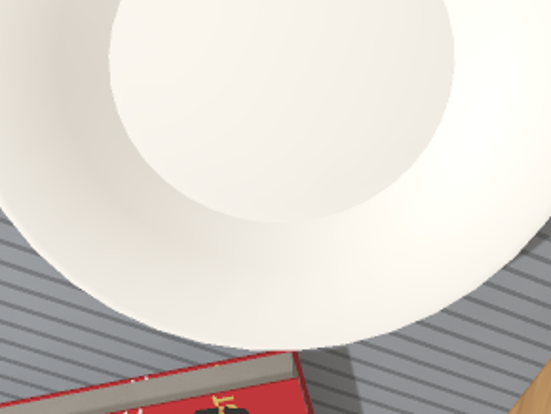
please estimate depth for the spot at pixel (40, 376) About 0.308 m.
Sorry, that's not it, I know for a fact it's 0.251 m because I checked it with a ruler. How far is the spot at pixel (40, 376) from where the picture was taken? 0.251 m.
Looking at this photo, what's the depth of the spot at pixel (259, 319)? About 0.221 m.
